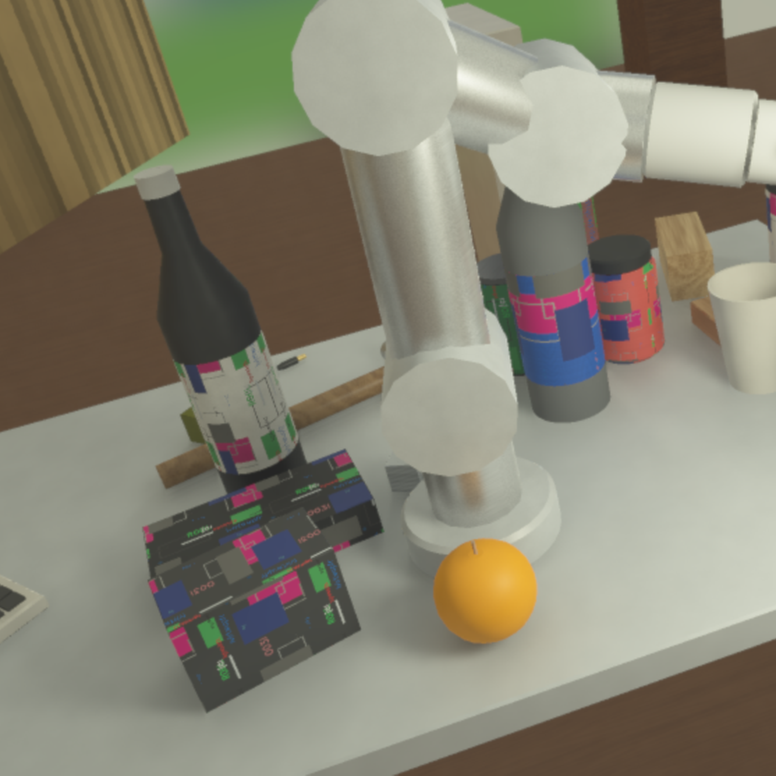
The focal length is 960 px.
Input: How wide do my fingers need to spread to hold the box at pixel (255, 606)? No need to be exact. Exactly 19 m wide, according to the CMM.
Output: I think there's been a mix-up: it looks like 0.11 m, not 19 m.
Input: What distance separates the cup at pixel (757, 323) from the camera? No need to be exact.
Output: 0.82 m.
